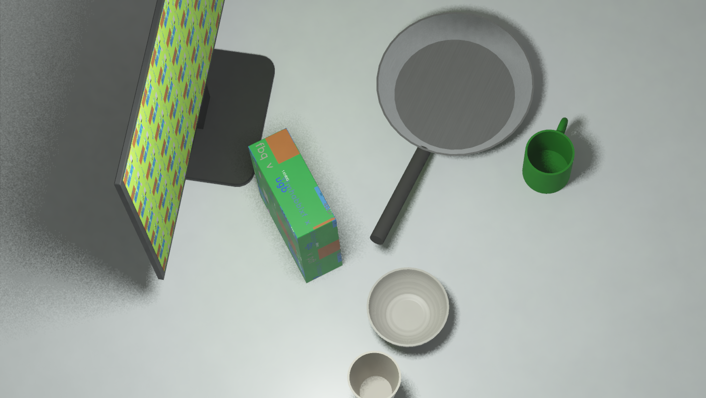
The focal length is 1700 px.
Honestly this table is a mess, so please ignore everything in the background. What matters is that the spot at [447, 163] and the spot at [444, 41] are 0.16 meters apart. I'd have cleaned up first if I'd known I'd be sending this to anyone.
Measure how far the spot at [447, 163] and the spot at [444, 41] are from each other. 0.16 meters
